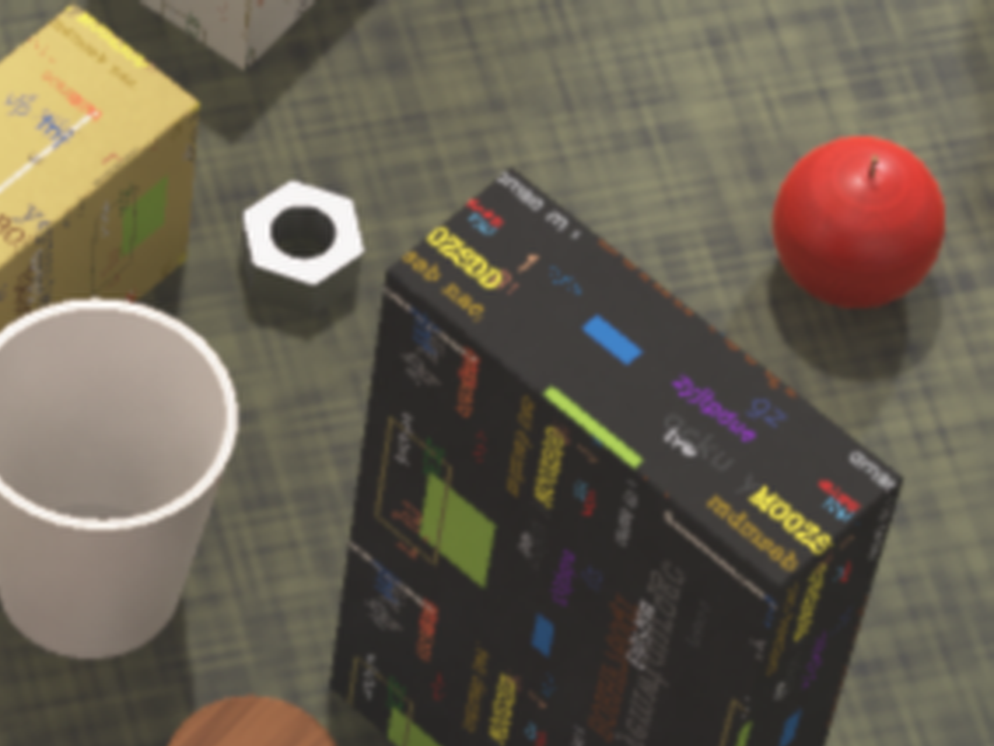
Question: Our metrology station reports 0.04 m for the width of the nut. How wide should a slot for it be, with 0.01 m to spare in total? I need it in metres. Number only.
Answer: 0.05

